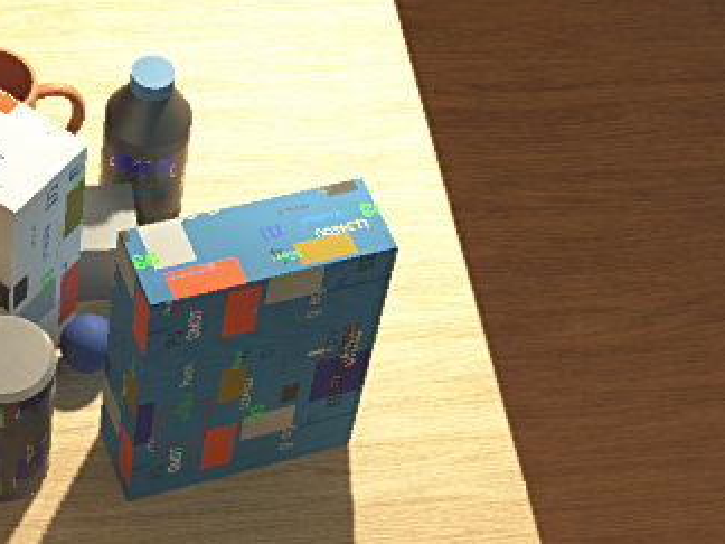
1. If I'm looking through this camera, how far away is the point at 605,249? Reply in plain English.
Its depth is about 9.2 ft.
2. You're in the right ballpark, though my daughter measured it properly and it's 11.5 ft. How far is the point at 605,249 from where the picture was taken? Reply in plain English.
That's given as 11.5 ft.
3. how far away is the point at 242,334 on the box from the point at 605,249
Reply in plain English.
I get 6.1 ft.
